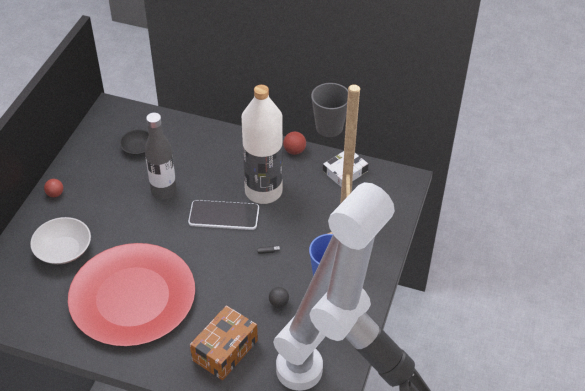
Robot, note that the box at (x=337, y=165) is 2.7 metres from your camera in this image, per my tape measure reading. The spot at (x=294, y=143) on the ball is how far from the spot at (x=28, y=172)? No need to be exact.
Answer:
Approximately 0.8 metres
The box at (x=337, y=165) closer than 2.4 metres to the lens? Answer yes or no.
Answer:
No
